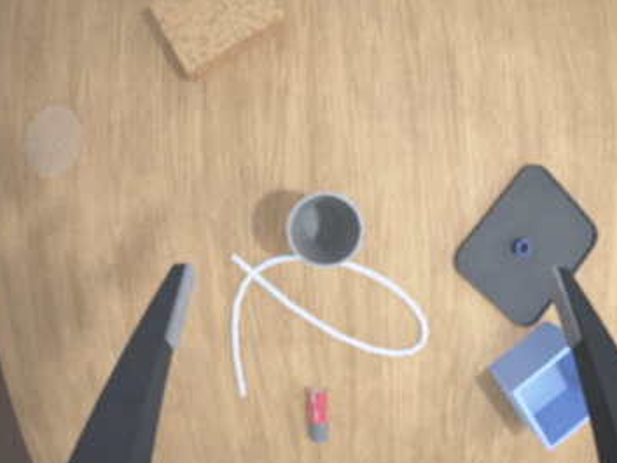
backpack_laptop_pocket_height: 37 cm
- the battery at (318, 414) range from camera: 47 cm.
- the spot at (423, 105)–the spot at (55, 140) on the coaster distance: 44 cm.
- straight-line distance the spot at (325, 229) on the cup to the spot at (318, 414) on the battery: 22 cm.
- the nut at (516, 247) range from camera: 46 cm.
